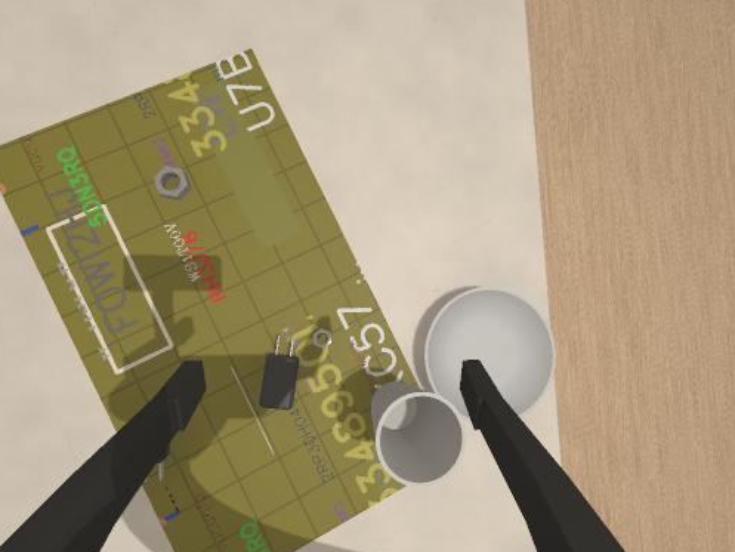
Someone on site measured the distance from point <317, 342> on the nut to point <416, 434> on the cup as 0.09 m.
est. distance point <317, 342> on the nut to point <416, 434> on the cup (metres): 0.09
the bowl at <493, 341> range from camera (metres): 0.312
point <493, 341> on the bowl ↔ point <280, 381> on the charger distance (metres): 0.155
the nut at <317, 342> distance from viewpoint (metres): 0.293
